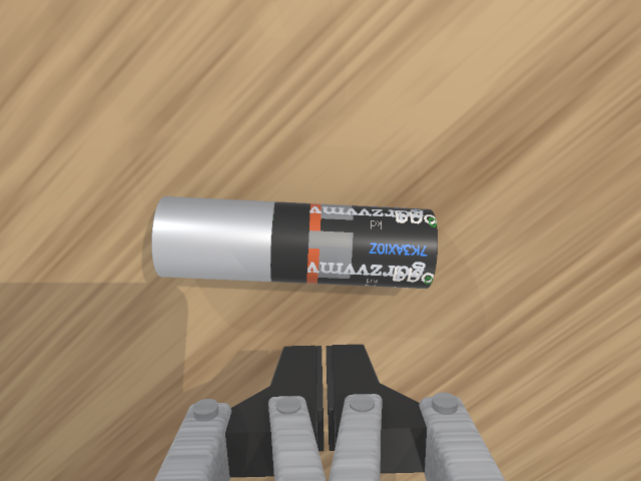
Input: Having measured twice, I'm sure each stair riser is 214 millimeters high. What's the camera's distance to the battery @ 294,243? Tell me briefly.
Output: The depth is 129 millimeters.
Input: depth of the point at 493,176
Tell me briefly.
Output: About 144 millimeters from the camera.
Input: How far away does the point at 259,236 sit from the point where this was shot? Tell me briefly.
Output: Close to 129 millimeters.
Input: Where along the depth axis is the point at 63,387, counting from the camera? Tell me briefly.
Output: Depth: 170 millimeters.
